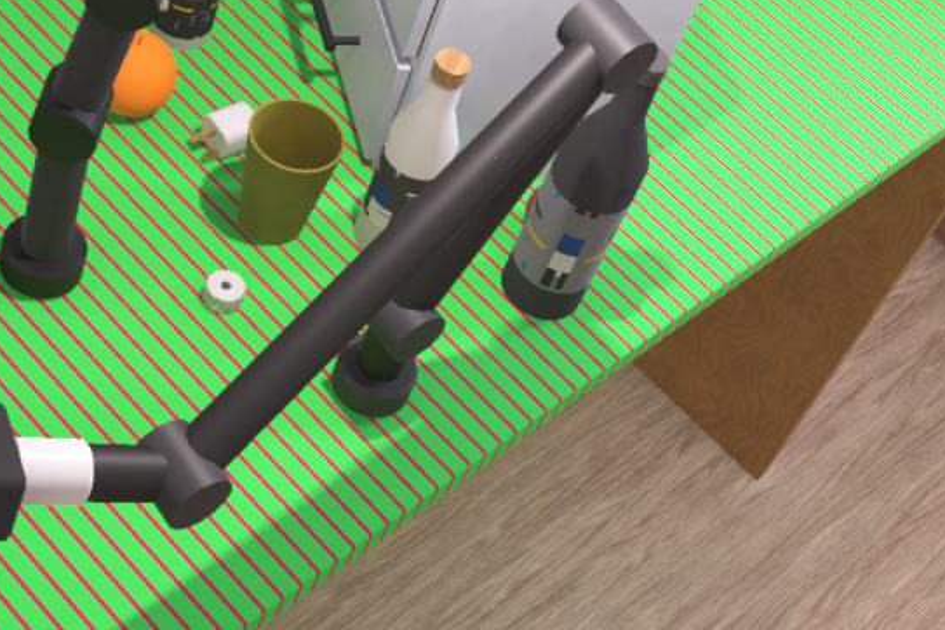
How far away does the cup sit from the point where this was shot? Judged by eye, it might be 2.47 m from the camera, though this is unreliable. Approximately 1.8 m.
